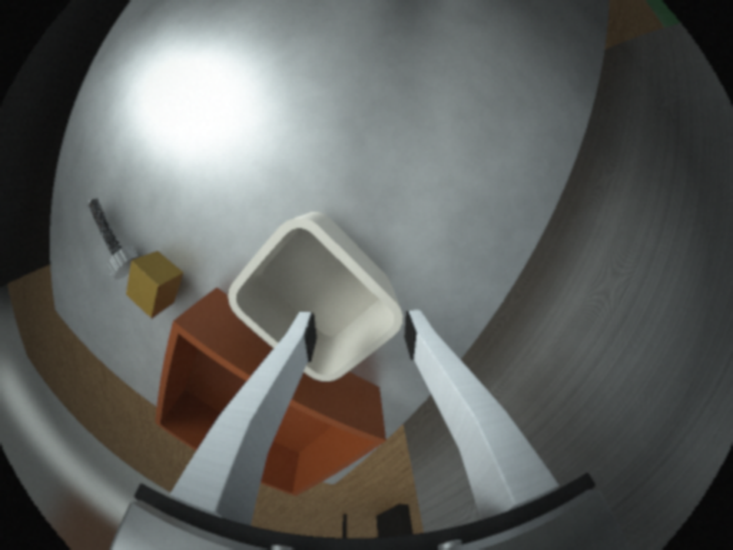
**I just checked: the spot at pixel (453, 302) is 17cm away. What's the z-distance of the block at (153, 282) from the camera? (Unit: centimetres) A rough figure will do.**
12cm

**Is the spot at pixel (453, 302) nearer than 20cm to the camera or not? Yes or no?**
yes

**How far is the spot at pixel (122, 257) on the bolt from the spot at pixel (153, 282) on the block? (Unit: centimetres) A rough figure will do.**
5cm

